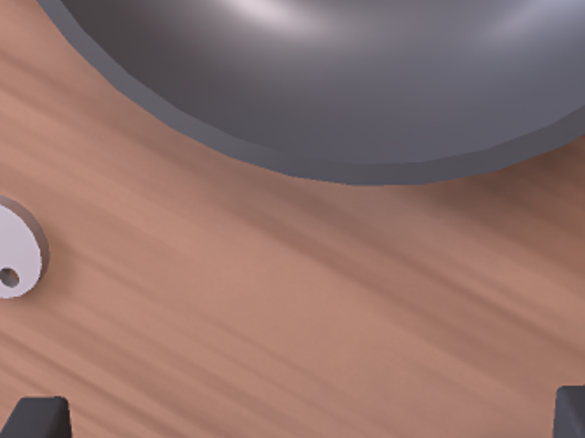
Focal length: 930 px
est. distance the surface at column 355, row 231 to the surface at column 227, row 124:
3.4 centimeters
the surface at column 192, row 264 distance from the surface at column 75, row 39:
4.9 centimeters
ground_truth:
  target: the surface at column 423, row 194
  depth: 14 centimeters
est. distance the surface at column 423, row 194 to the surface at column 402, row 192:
0.3 centimeters
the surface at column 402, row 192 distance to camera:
14.1 centimeters
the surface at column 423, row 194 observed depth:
14 centimeters
